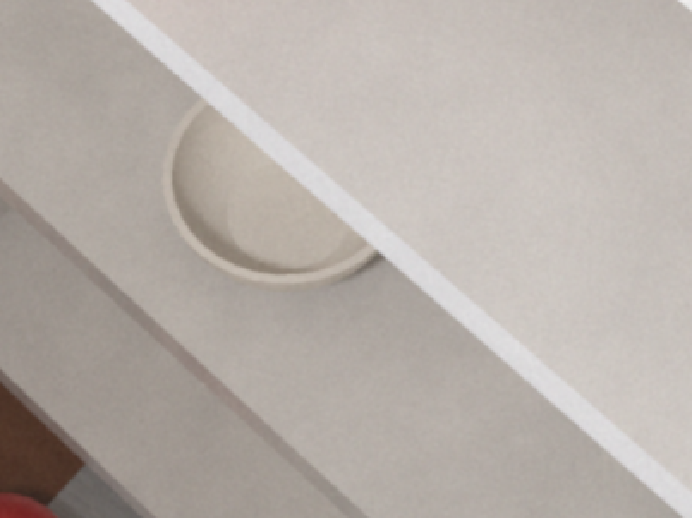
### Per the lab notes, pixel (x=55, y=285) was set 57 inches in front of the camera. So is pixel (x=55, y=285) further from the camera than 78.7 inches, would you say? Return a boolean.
false

